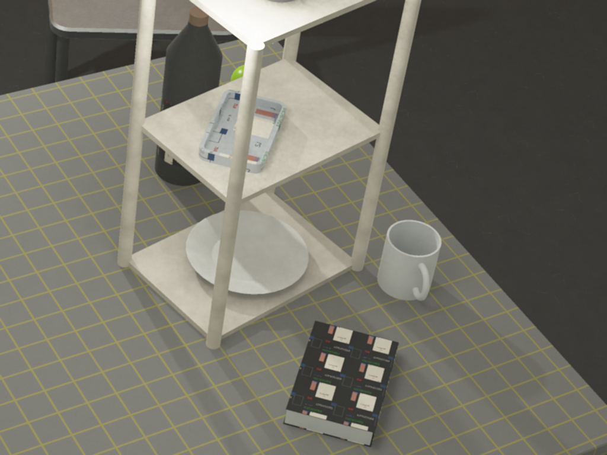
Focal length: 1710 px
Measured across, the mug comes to 0.08 m.
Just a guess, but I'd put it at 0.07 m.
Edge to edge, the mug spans 0.08 m.
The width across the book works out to 0.13 m.
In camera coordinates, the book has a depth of 2.44 m.
